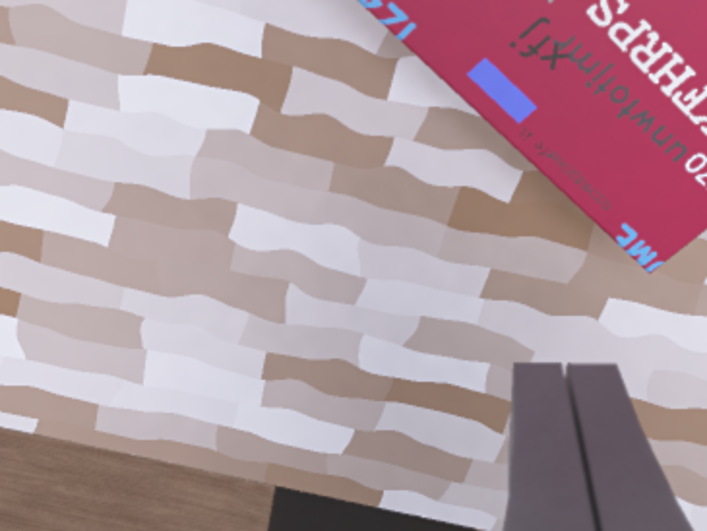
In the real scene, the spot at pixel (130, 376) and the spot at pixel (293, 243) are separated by 2.4 inches, point to point.
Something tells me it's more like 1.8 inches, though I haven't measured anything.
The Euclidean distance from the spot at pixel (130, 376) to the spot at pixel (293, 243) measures 2.4 inches.
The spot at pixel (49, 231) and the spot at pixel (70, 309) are 0.9 inches apart.
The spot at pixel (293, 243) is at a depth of 12 inches.
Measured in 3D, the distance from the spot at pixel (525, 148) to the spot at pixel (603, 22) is 1.2 inches.
